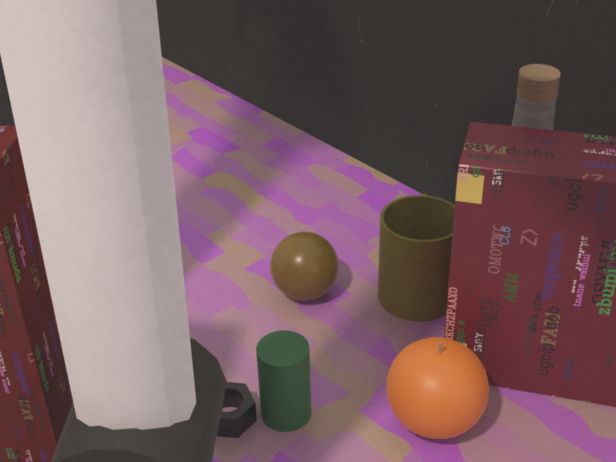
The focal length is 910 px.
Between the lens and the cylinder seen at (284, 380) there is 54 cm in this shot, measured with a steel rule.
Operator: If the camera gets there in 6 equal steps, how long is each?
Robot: It works out to 9 cm.
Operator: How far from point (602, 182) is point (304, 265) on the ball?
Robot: 22.4 cm
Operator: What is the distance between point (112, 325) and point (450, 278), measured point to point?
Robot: 25.9 cm
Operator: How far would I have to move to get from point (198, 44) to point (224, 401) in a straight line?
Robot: It comes to 57.8 cm.
